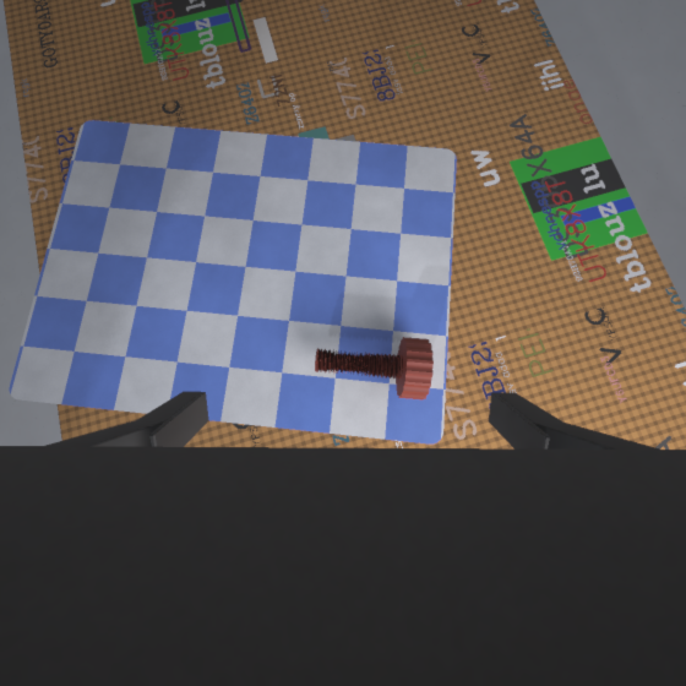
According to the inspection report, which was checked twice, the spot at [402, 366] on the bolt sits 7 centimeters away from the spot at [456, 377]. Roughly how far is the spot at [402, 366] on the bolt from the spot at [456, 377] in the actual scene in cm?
7 cm
